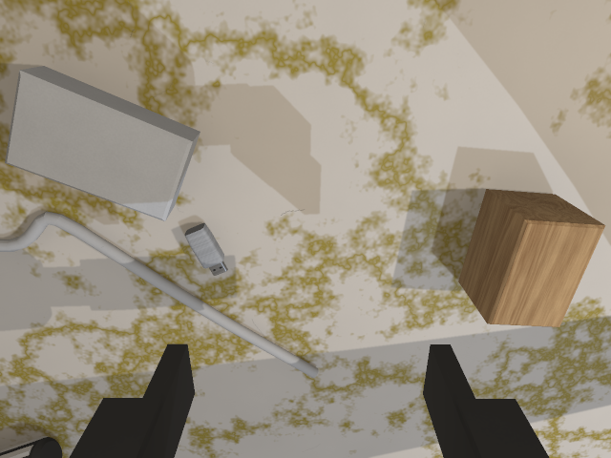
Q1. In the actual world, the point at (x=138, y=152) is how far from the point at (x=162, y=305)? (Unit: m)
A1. about 0.094 m

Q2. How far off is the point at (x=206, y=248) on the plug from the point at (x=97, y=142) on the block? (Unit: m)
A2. about 0.067 m

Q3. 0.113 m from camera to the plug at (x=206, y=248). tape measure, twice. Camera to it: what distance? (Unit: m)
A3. 0.113 m

